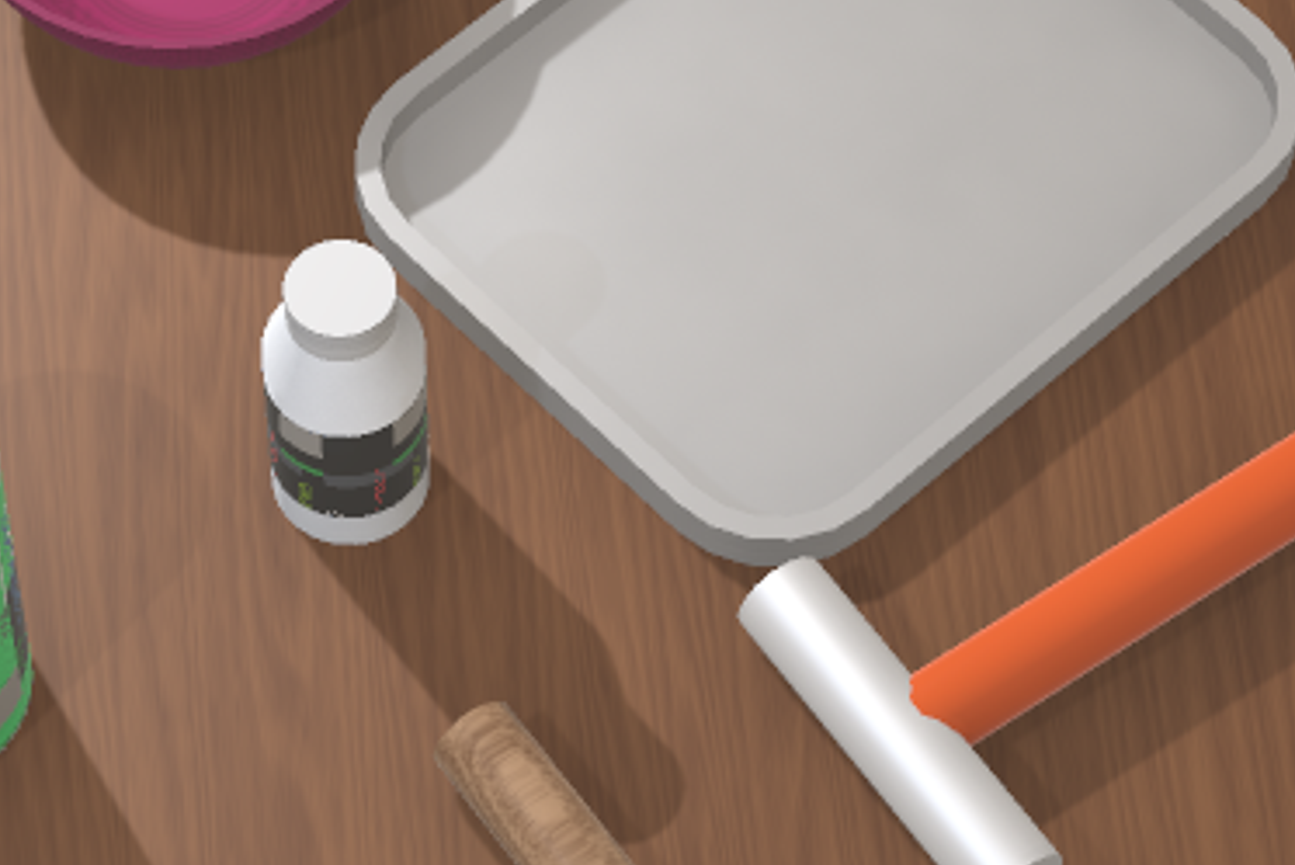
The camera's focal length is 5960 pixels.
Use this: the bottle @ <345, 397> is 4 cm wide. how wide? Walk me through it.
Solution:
Actual size = 4.0 cm (from the question)
There's nothing to calculate: the width is 4.0 cm.
